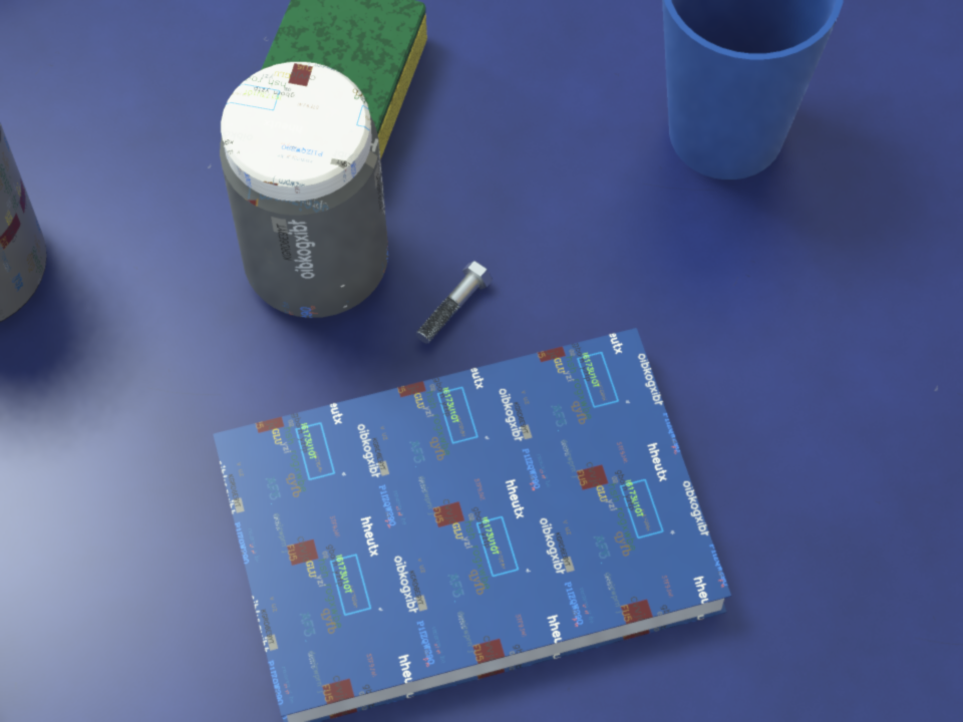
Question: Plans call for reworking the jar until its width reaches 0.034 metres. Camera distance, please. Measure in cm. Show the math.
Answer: True size ≈ 6.6 cm
Edges: (230, 204), (381, 174)
Size in pixels = √((381 - 230)² + (204 - 174)²) = 154 px
Focal length ≈ 2080 px
Distance = focal length × true size / size in pixels = 2080 × 6.6 / 154 = 89.1 cm
